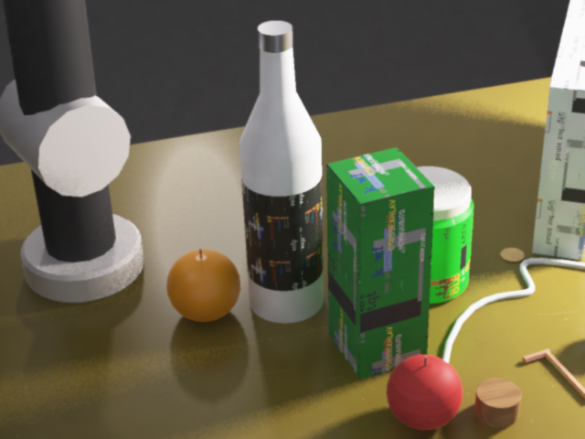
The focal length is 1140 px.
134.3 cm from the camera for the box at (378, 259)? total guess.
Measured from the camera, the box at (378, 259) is 99.1 cm away.
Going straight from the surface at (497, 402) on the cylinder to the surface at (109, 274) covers 41.5 cm.
